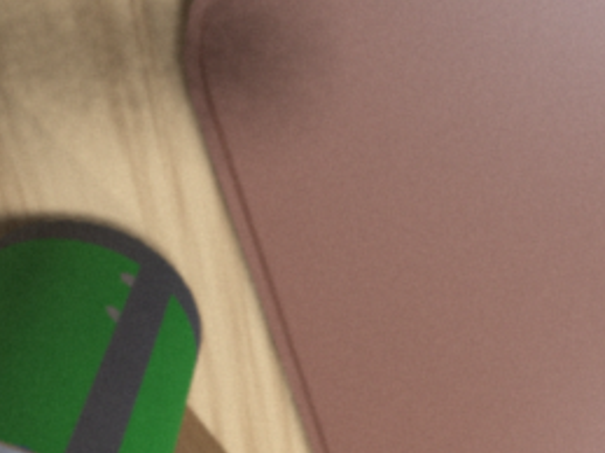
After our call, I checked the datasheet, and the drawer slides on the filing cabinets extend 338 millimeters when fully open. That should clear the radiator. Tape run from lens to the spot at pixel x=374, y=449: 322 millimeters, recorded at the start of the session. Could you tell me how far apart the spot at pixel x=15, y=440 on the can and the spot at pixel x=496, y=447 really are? Straight line: 180 millimeters.
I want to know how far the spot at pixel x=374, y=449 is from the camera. The camera is 322 millimeters from the spot at pixel x=374, y=449.
